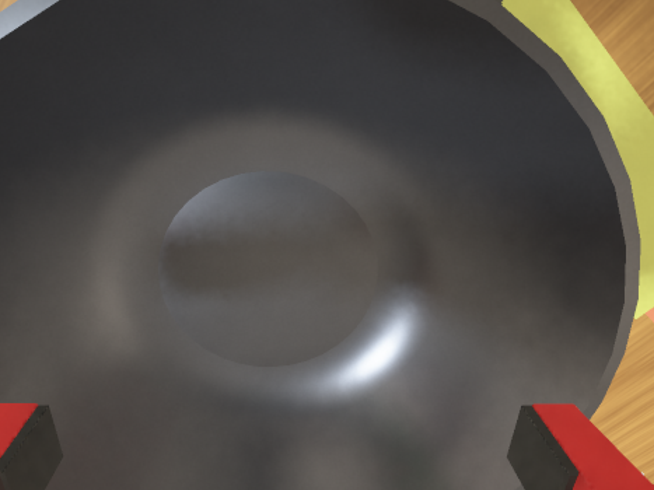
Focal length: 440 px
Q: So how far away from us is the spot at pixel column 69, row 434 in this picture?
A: It's 12.7 centimetres away.
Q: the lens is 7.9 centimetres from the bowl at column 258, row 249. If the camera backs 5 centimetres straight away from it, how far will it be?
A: It works out to 12.9 centimetres.
